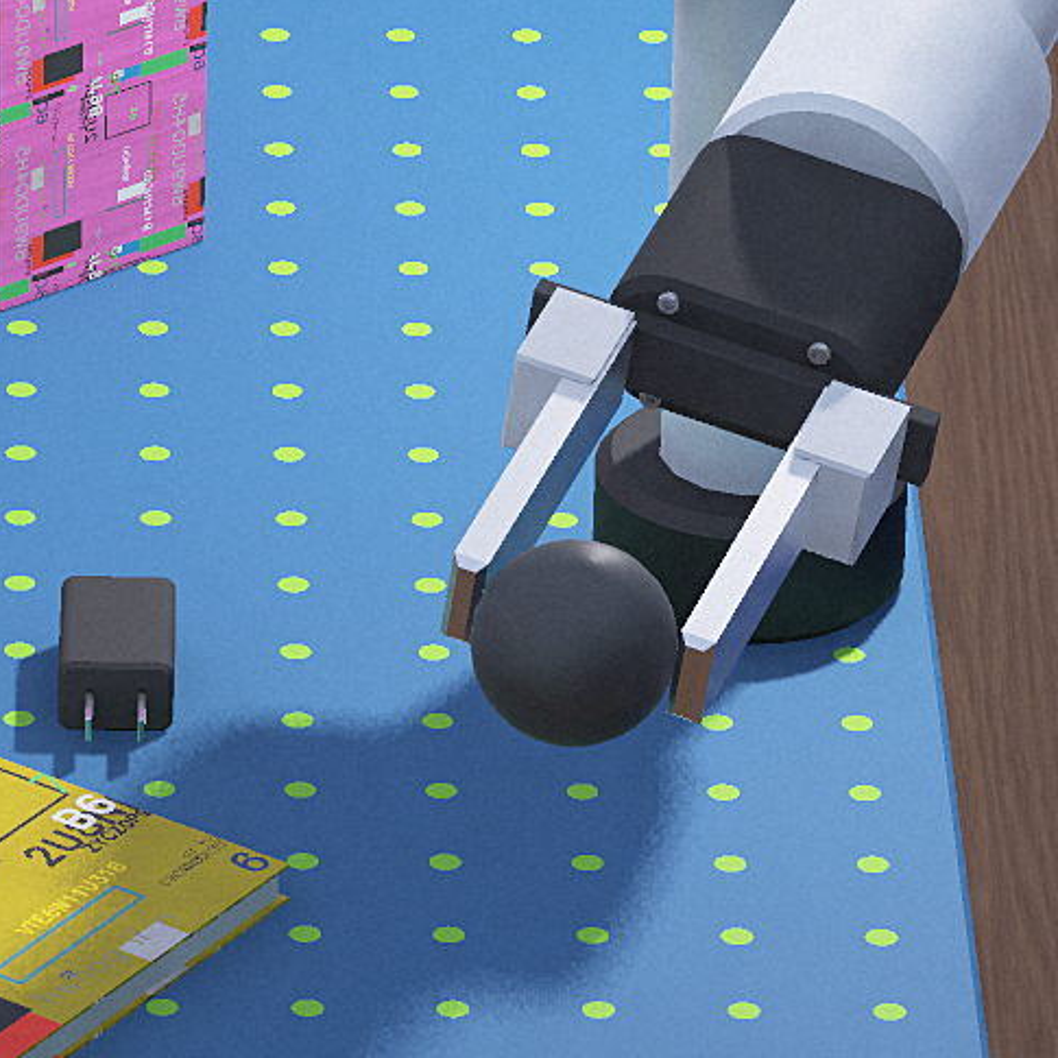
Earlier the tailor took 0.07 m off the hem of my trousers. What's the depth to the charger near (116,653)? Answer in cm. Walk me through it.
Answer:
Physical size ≈ 2.7 cm
Edge pixels: (60, 657), (174, 660)
Size in pixels = √((174 − 60)² + (660 − 657)²) = 114 px
Focal length ≈ 12420 px
Distance = focal length × physical size / size in pixels = 12420 × 2.7 / 114 = 294.2 cm
